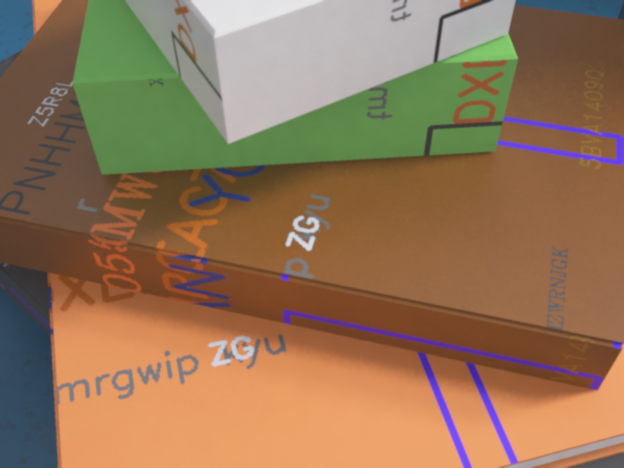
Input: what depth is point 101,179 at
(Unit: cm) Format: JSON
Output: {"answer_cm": 19.8}
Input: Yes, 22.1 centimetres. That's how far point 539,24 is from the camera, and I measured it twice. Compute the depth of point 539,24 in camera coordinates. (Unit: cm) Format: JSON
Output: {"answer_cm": 22.1}
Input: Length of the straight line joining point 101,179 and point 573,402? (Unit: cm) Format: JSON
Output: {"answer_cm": 12}
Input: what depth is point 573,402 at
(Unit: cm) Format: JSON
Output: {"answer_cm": 16.6}
